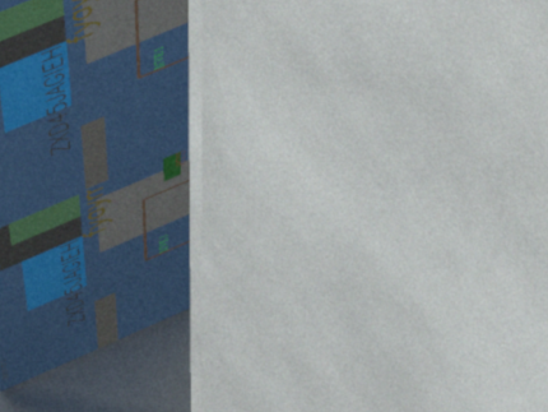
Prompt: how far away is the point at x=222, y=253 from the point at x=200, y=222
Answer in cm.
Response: about 1.3 cm

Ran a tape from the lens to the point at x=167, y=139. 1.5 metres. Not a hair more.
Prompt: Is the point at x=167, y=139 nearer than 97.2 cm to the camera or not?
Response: no

